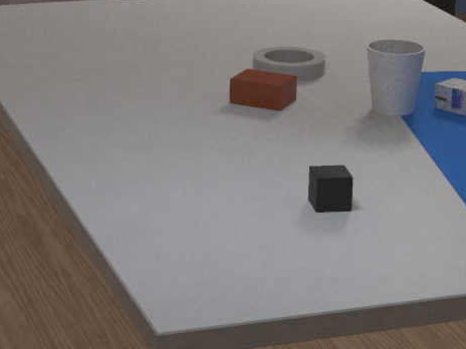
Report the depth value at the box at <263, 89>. around 2.2 metres
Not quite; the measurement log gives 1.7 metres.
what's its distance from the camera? 1.7 metres
